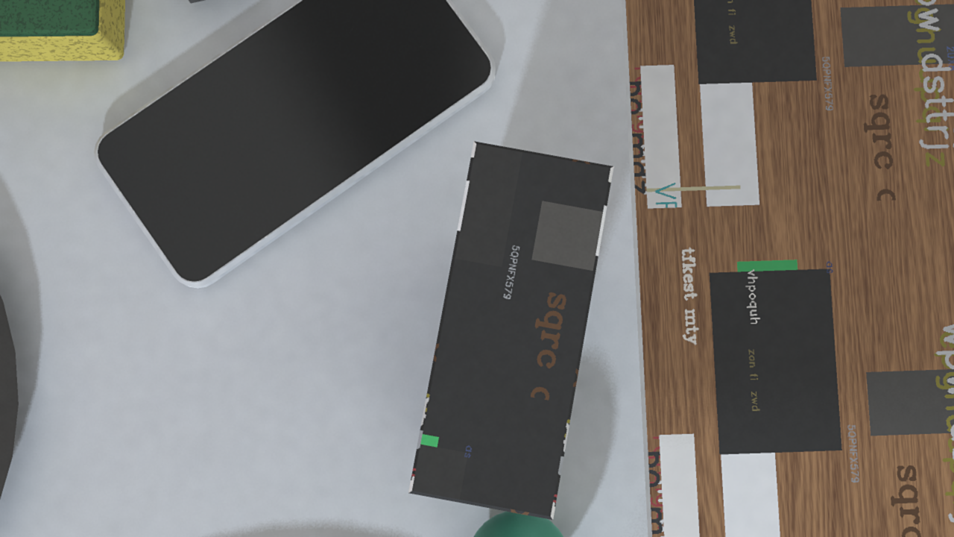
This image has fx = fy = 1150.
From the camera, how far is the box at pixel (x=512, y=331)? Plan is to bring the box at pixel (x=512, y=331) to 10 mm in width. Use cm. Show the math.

Physical size ≈ 3.6 cm
Edges: (441, 317), (583, 343)
Apparent size = √((583 − 441)² + (343 − 317)²) = 144 px
Depth = focal length × physical size ÷ apparent size = 1150 × 3.6 ÷ 144 = 28.8 cm
